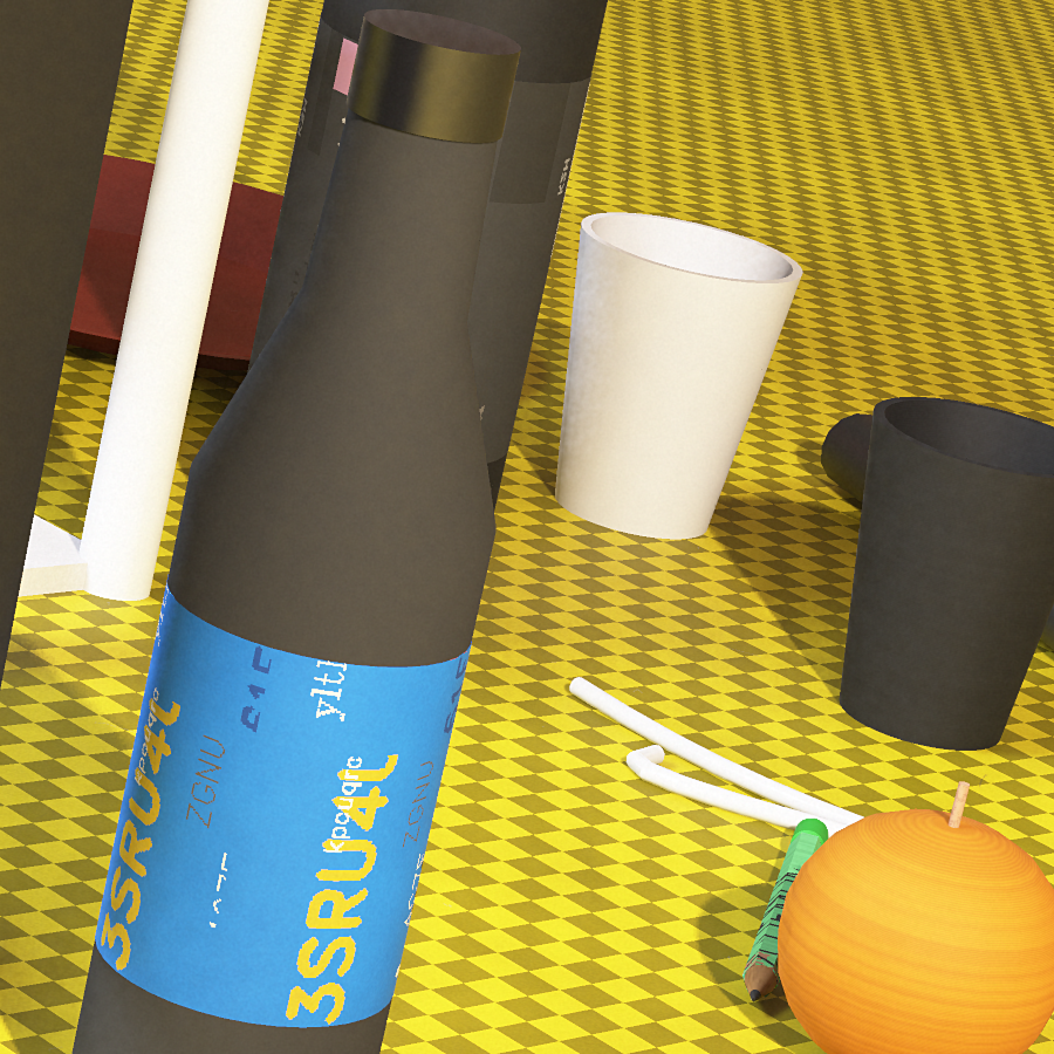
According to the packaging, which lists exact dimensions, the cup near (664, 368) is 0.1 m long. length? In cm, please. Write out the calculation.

True span = 10.0 cm (as stated)
No estimate is needed, so the answer is 10.0 cm.
